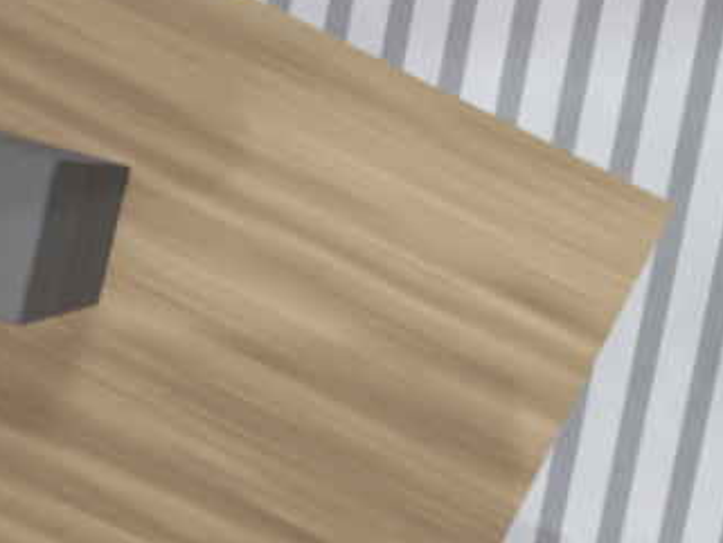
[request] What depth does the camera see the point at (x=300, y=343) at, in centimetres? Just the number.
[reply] 13.8
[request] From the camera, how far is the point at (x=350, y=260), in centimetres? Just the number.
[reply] 13.6
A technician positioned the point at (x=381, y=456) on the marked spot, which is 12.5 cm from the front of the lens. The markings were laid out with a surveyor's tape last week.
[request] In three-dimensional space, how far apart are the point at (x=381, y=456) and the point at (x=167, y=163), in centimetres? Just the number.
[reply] 5.4
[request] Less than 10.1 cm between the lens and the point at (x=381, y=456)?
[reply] no
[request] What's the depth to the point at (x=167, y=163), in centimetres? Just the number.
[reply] 12.6
